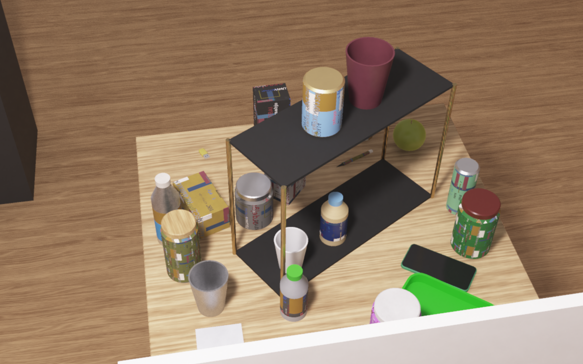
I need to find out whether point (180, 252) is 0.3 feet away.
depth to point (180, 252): 5.1 feet.
